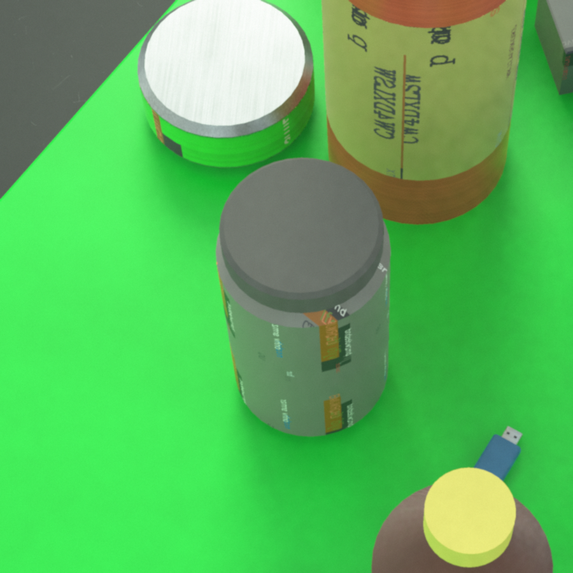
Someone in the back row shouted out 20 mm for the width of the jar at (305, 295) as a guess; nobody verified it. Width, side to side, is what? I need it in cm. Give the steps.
Depth ≈ 68.6 cm
Endpoints: (222, 297), (389, 297)
Size in the image = 389 - 222 = 167 px
Focal length ≈ 1710 px
Actual size = depth · size in the image / focal length = 68.6 · 167 / 1710 = 6.7 cm
